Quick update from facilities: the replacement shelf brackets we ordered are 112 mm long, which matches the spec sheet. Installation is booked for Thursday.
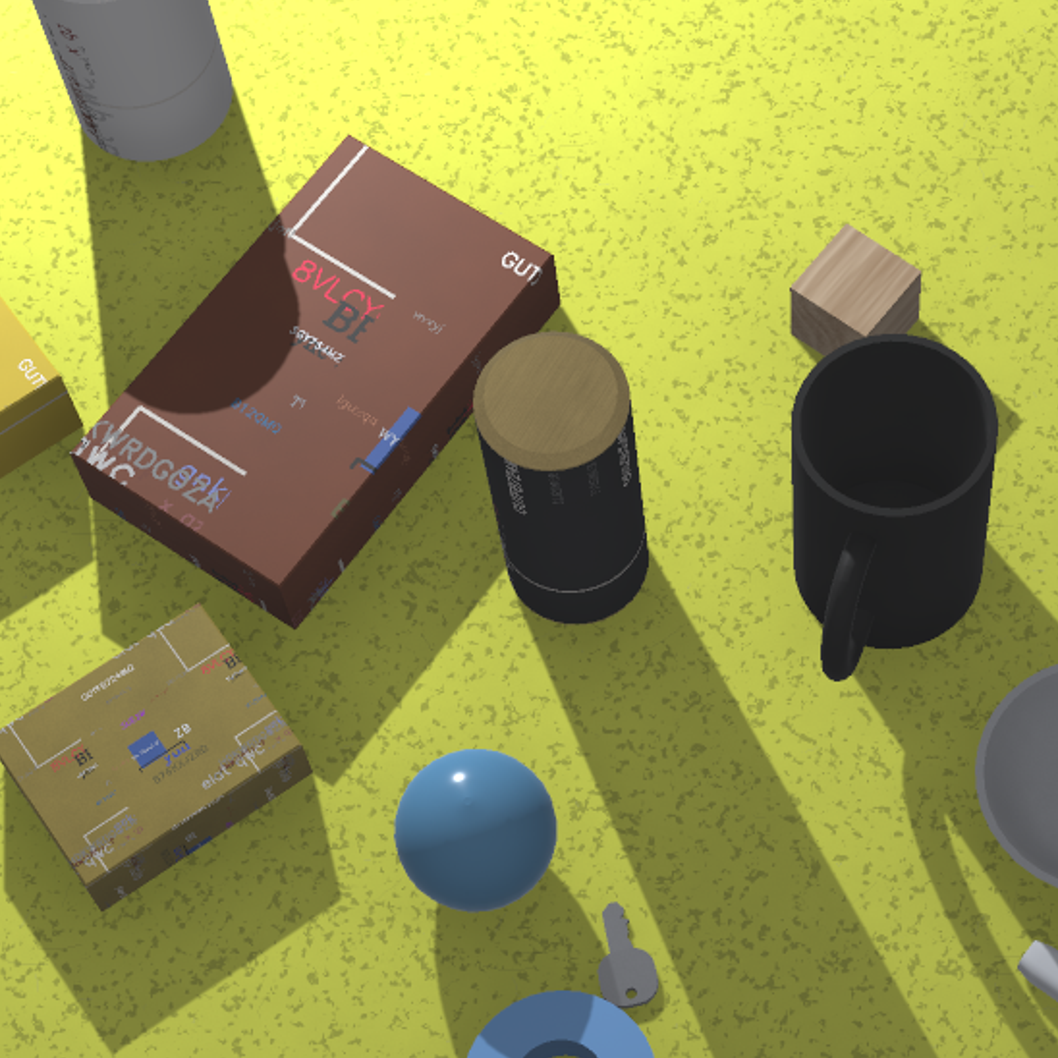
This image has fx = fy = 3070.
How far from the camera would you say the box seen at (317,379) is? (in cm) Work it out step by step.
True size ≈ 17.2 cm
Endpoints: (175, 550), (459, 202)
Size in pixels = √((459 - 175)² + (550 - 202)²) = 449 px
Distance = focal length · true size / size in pixels = 3070 · 17.2 / 449 = 117.6 cm
